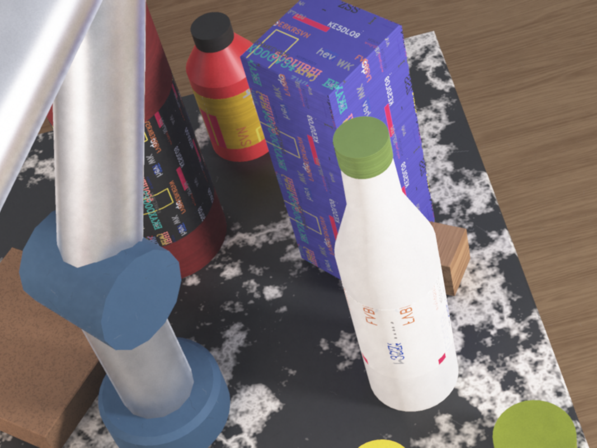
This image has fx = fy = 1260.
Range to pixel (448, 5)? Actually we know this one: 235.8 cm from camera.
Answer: 235.8 cm
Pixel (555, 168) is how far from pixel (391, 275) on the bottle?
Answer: 128.4 cm
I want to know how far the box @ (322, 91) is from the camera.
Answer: 85.7 cm
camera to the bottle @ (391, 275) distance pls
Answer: 83.3 cm
